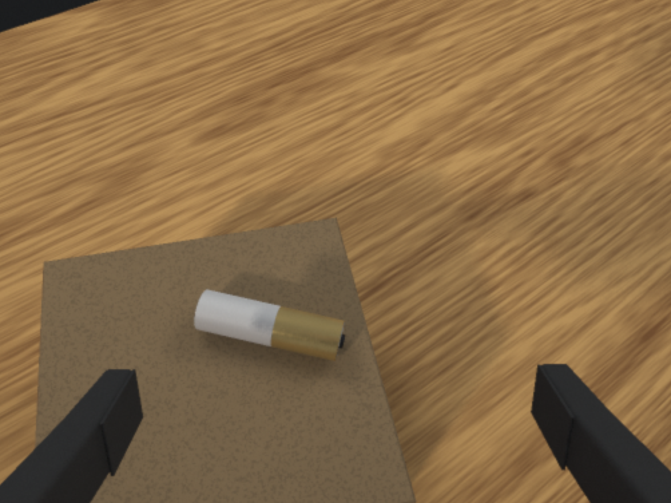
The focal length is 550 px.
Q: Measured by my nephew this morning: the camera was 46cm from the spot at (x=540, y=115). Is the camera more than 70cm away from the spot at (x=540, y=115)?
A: no
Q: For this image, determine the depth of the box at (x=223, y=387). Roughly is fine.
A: Depth: 23cm.
